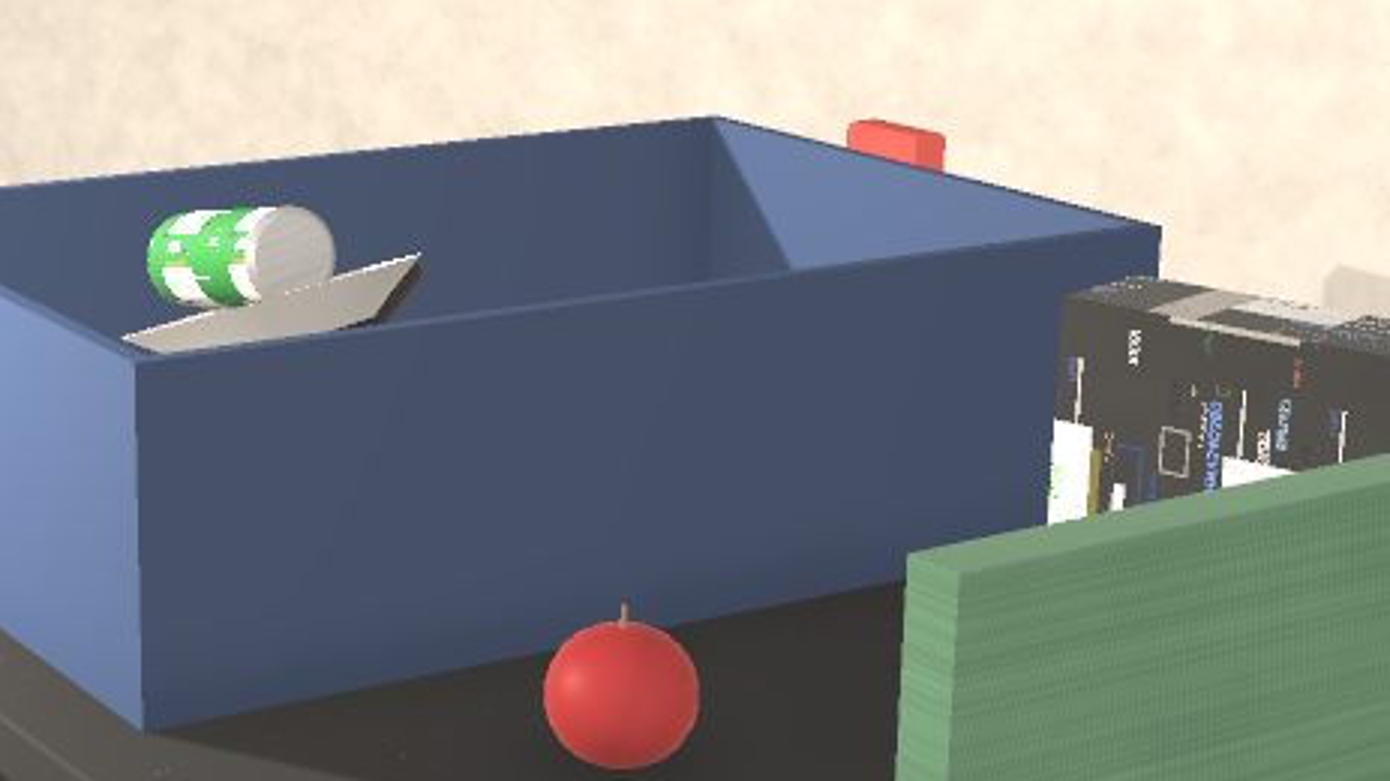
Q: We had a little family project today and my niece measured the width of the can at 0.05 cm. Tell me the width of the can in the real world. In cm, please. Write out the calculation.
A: 0.05 cm can't be right, so I'll go by the picture.
Depth ≈ 157.1 cm
Endpoints: (238, 212), (244, 305)
Size in the image = √((244 − 238)² + (305 − 212)²) = 93 px
Focal length ≈ 2990 px
Real size = depth × size in the image / focal length = 157.1 × 93 / 2990 = 4.9 cm
